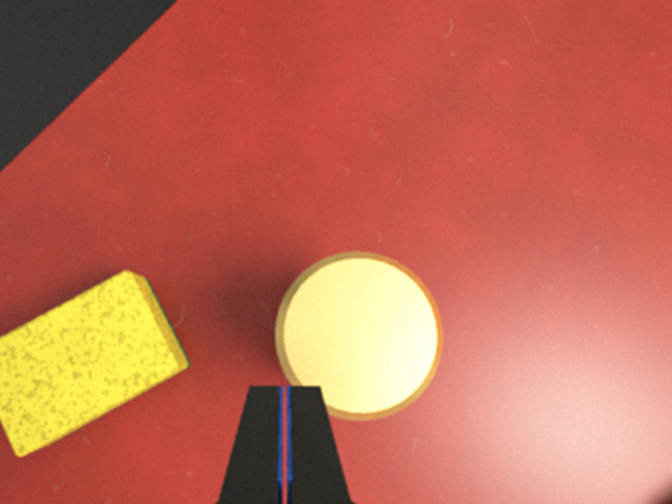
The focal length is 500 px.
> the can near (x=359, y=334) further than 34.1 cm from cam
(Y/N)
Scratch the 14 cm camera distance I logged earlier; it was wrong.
N.
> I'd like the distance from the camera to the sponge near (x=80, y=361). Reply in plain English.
It's roughly 27.7 cm from the lens.
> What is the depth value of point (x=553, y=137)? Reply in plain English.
Approximately 36.1 cm.
